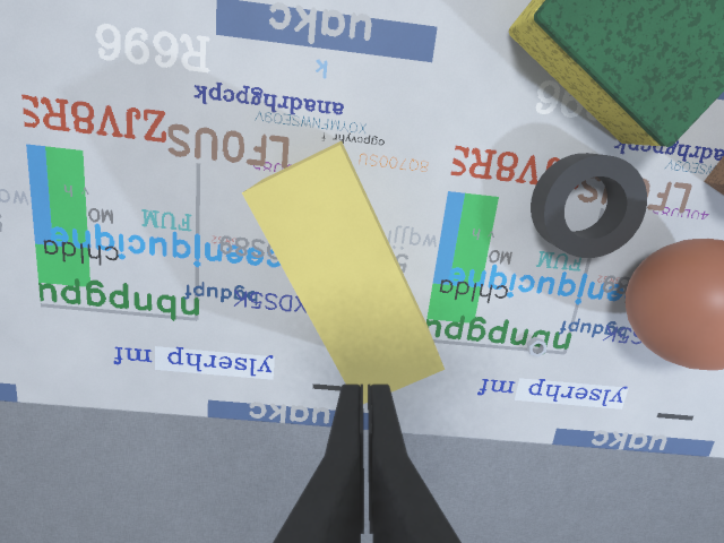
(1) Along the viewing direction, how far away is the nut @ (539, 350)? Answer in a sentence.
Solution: The nut @ (539, 350) has a depth from the camera of 11.2 inches.
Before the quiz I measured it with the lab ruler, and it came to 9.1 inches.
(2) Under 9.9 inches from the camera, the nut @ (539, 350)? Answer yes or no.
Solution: yes
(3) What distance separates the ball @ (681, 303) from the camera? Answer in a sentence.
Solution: The range from the camera to the ball @ (681, 303) is 7.1 inches.
